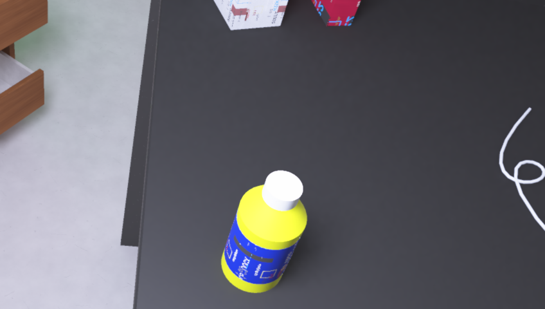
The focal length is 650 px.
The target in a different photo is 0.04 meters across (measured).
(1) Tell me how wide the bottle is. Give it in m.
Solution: about 0.06 meters
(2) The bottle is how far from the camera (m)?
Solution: about 0.52 meters
